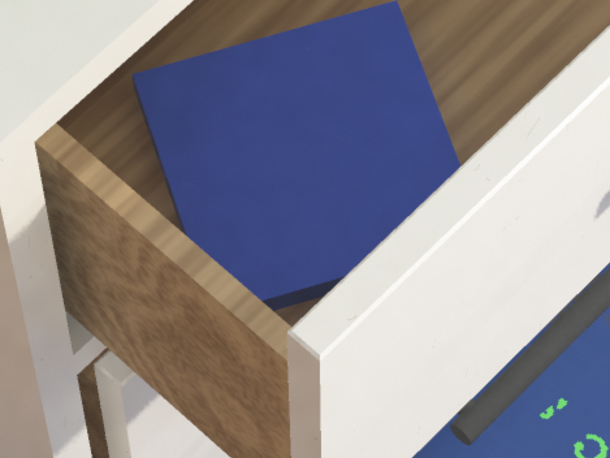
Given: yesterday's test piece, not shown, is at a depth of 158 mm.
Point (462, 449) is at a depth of 1303 mm.
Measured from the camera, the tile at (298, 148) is 988 mm away.
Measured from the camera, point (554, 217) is 902 mm away.
